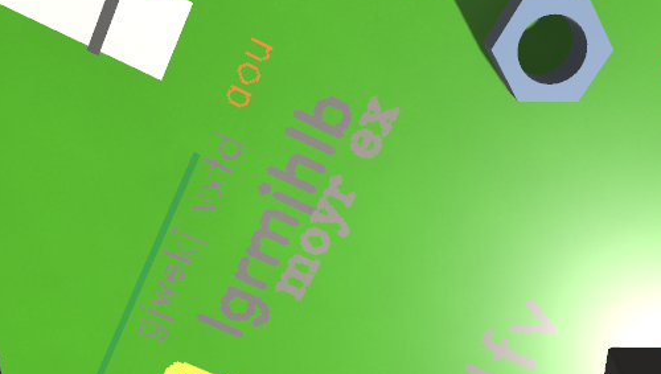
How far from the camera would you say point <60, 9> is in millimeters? 191 mm or so.
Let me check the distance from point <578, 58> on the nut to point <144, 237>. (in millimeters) Somewhere around 128 mm.
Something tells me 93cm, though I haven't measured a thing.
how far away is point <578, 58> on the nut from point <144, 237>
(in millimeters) Roughly 128 mm in a straight line.
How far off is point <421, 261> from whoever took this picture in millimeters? Its depth is about 209 mm.
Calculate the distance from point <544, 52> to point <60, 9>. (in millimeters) Just about 125 mm.
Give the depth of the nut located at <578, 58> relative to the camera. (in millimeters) The depth is 180 mm.
